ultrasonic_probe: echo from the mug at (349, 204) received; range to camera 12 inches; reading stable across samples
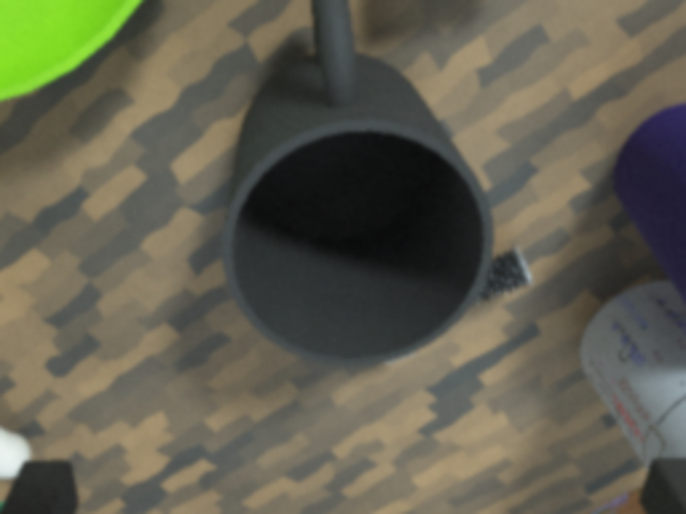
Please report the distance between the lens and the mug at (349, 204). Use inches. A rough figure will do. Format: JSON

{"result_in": 12}

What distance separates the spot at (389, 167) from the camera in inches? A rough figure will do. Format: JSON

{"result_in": 12}

